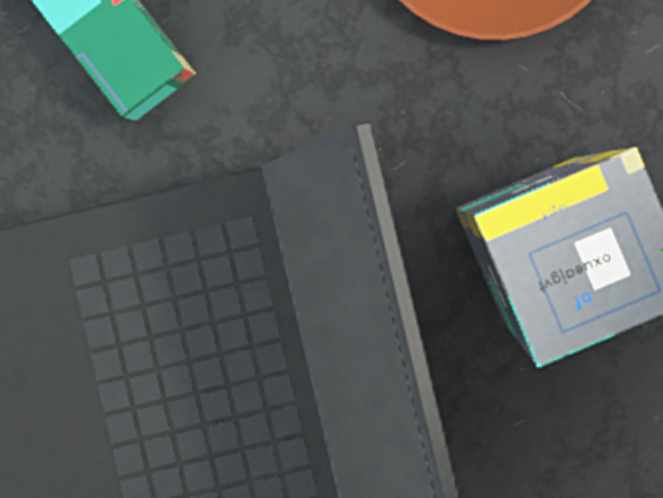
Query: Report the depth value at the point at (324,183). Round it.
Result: ~58cm
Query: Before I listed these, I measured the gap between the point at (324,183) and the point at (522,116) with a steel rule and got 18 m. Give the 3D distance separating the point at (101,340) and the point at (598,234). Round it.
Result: ~33cm
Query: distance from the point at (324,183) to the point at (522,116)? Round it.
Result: About 18cm, going by the photo. Is 18 m a typo?
